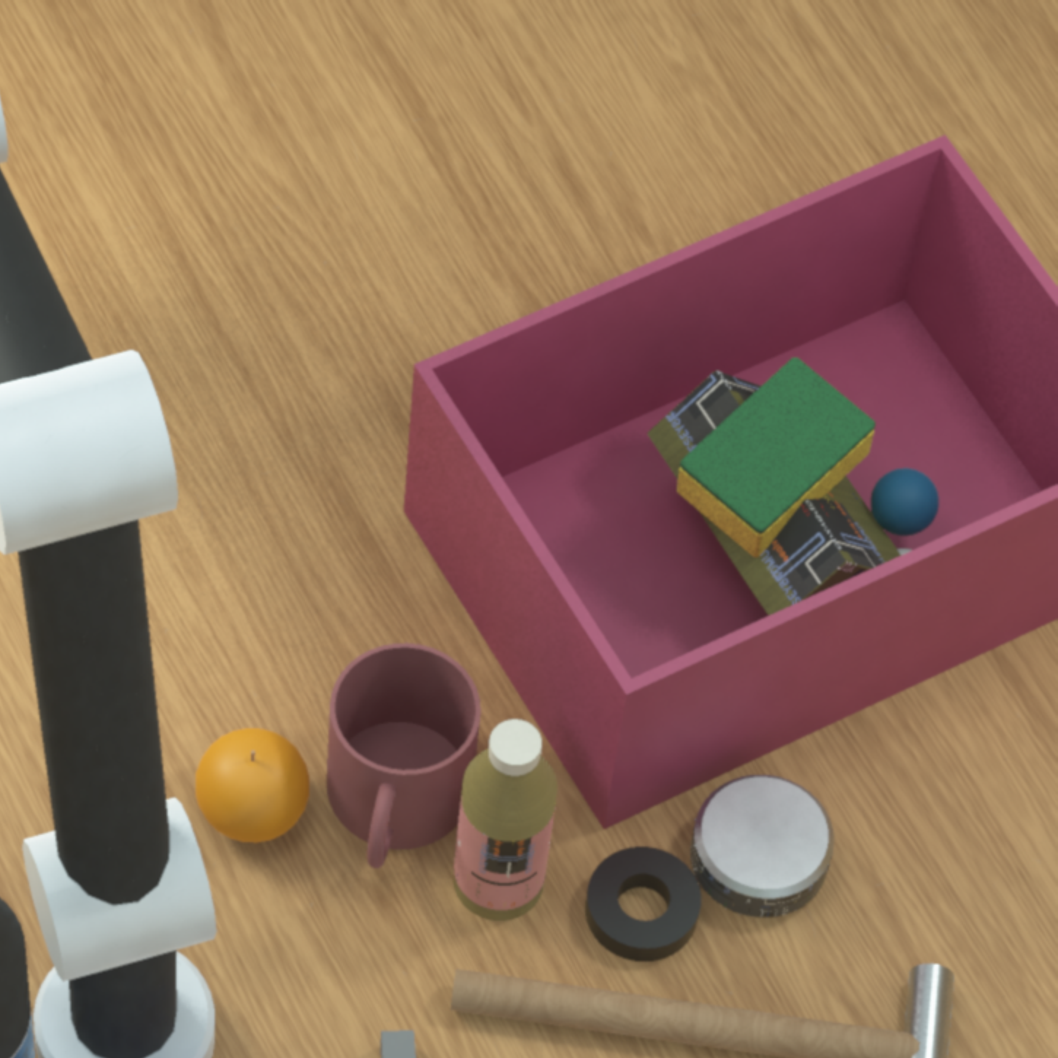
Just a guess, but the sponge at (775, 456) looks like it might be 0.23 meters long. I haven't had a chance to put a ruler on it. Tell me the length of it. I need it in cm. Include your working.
Depth: about 268.9 cm
Edge pixels: (710, 517), (842, 394)
Apparent size = sqrt((842 - 710)^2 + (517 - 394)^2) = 180 px
Focal length: about 4380 px
Actual size = depth * apparent size / focal length = 268.9 * 180 / 4380 = 11.1 cm
